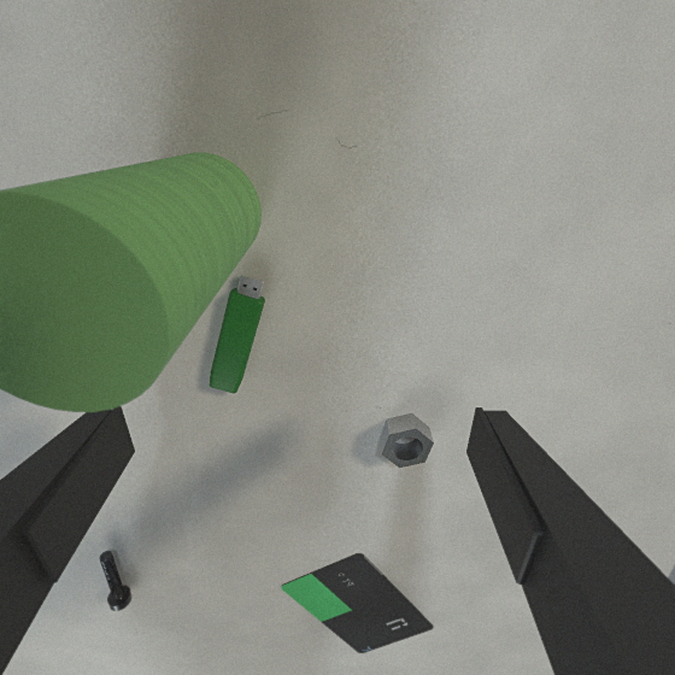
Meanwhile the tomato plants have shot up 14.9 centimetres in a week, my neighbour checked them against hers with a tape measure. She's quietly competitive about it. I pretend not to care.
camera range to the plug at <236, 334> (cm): 14.8
